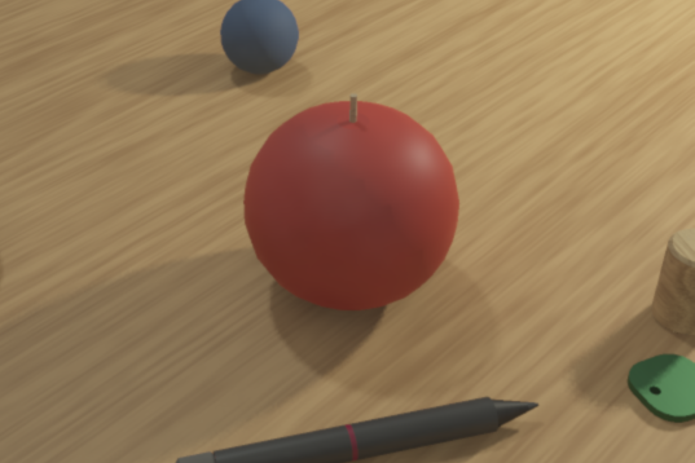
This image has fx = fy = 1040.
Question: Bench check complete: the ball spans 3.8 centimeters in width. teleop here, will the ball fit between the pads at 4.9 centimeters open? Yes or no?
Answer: Yes

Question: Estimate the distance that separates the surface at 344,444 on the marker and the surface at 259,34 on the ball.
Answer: About 24.1 centimeters

